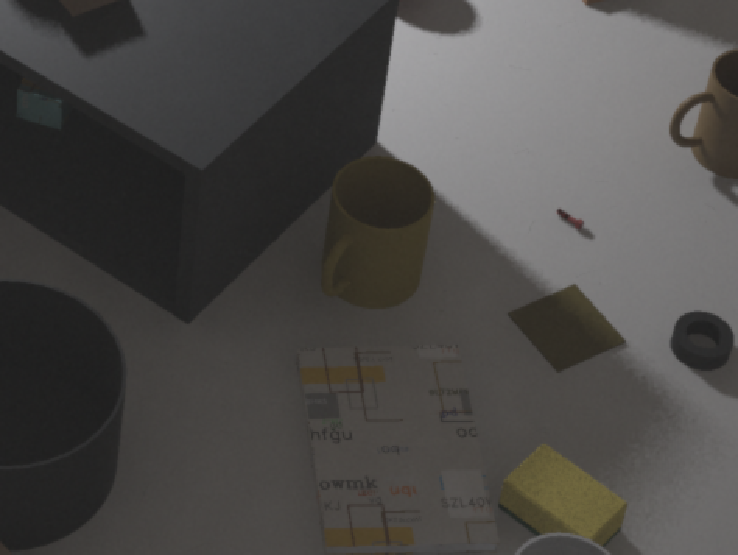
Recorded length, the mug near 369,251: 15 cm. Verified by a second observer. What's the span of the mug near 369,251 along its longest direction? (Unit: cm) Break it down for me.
Real size ≈ 15.0 cm, as given
Answer: 15.0 cm
